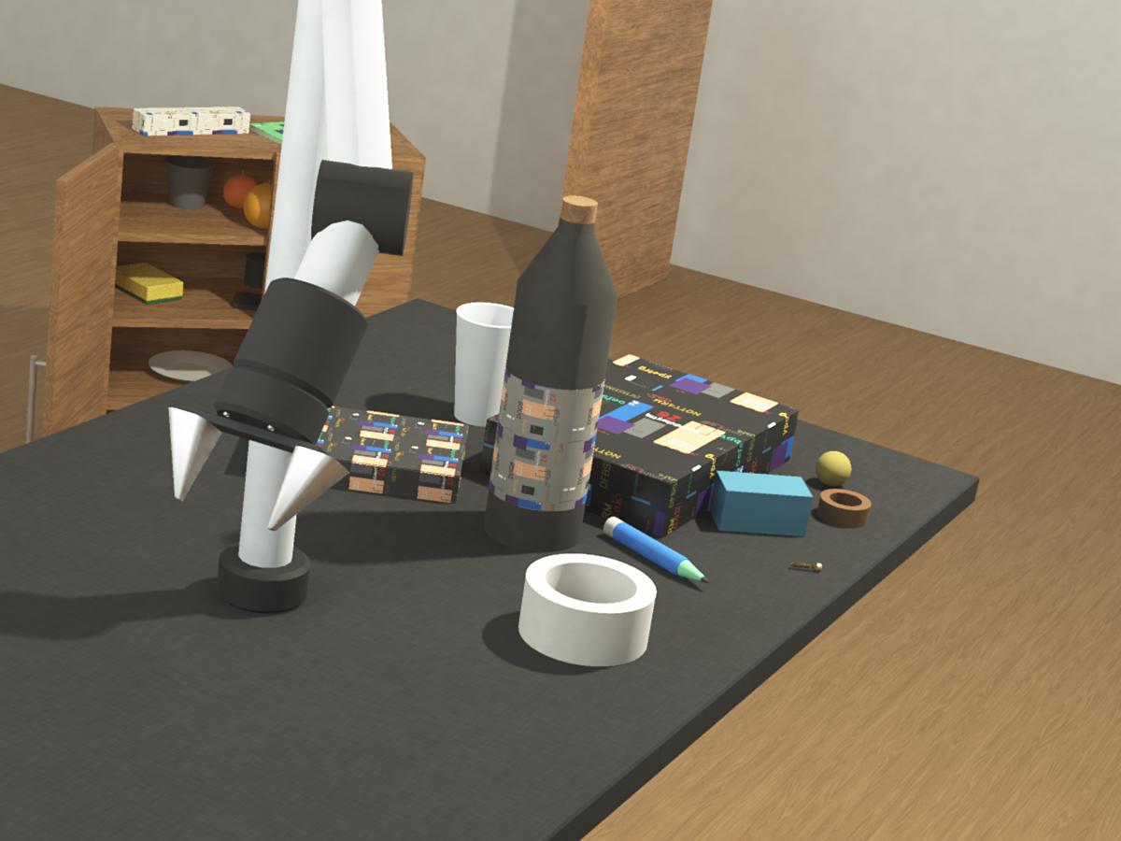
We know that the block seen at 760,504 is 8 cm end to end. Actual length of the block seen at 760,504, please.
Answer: 8 cm
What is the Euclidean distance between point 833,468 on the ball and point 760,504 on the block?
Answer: ~13 cm
